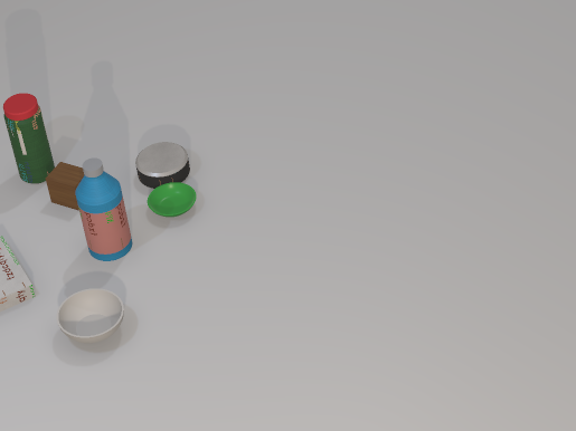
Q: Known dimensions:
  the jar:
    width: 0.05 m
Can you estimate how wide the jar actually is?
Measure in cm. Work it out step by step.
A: True size = 5.0 cm, as given
There's nothing to calculate: the width is 5.0 cm.
